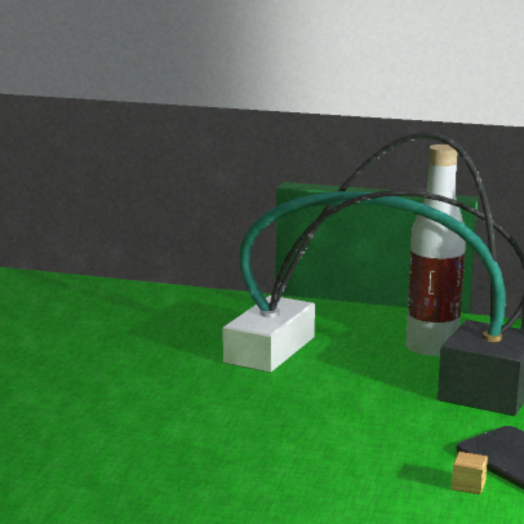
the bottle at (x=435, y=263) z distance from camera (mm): 1306
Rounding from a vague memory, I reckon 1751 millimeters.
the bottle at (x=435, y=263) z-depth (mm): 1306
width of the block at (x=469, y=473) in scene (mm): 28
